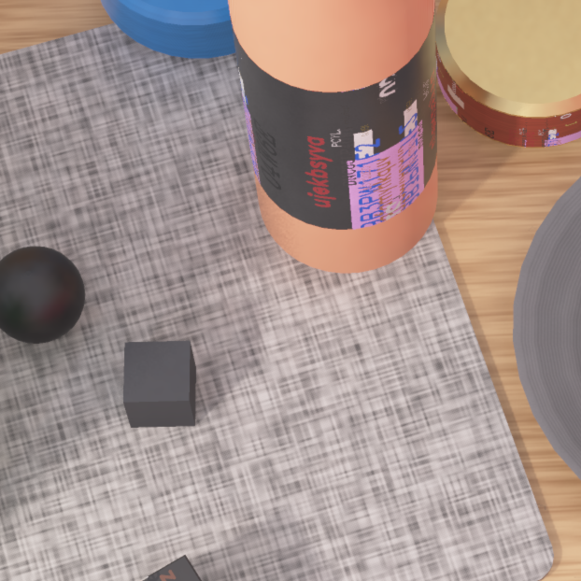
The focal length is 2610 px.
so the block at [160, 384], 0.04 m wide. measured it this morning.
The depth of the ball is 1.46 m.
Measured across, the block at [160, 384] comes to 0.04 m.
